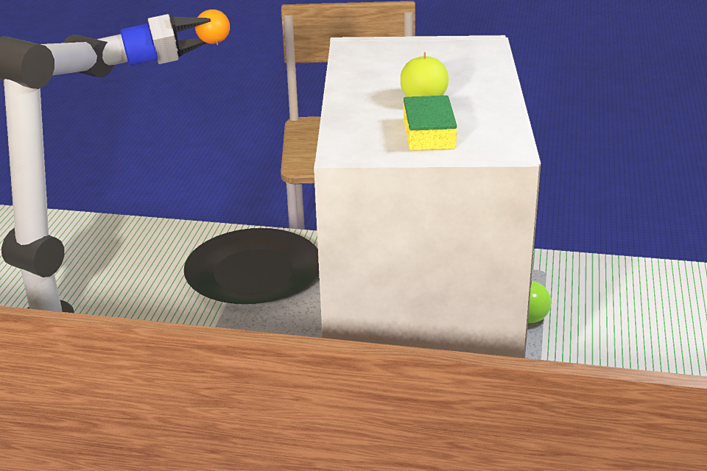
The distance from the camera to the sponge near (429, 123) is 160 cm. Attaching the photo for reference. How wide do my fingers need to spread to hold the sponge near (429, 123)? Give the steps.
Distance ≈ 160.0 cm (given)
Endpoints: (404, 123), (455, 121)
Size in pixels = √((455 - 404)² + (123 - 121)²) = 51 px
Focal length ≈ 1050 px
Physical size = distance × size in pixels / focal length = 160.0 × 51 / 1050 = 7.8 cm
